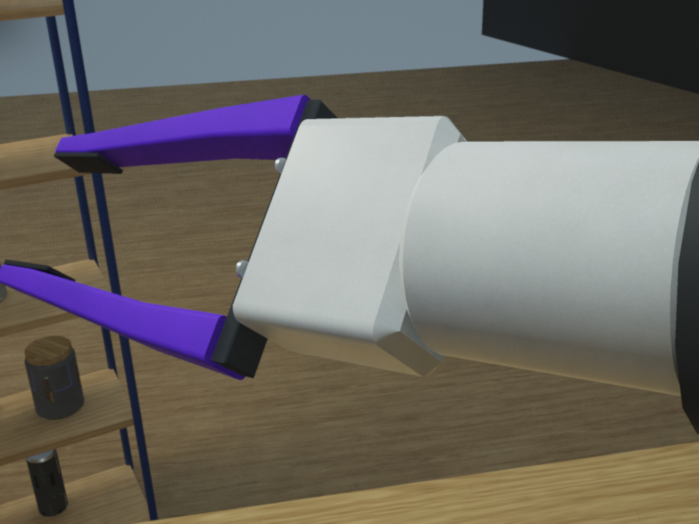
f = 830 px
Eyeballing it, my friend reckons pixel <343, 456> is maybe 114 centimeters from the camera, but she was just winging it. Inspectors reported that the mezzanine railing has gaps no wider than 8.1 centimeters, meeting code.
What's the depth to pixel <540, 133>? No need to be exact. ~358 centimeters
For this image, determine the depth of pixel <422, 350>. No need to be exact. ~21 centimeters
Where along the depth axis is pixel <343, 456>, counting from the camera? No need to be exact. ~169 centimeters
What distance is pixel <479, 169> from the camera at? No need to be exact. ~19 centimeters
